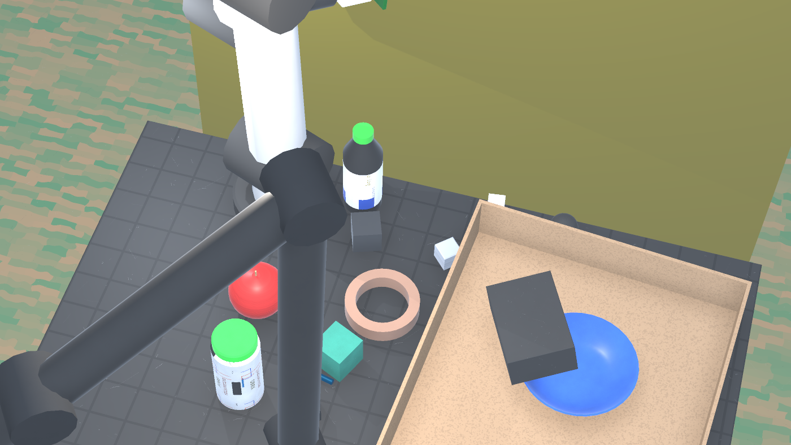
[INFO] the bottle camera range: 2.27 m.
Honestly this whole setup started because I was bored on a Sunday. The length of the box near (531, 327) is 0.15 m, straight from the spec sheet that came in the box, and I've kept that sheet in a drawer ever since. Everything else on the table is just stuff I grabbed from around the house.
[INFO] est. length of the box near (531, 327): 0.15 m.
